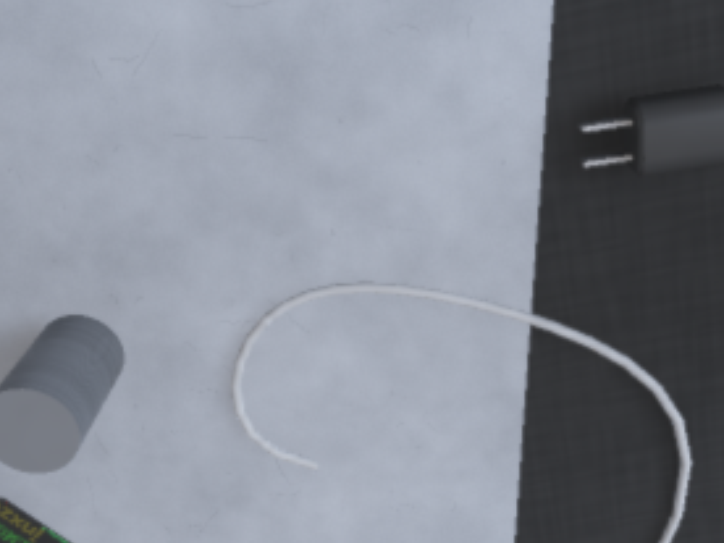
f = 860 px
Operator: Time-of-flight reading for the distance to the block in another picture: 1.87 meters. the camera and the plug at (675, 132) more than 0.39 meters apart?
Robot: No
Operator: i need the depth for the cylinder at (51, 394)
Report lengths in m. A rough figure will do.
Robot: Close to 0.3 meters.
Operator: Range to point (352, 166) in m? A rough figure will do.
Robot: Around 0.33 meters.
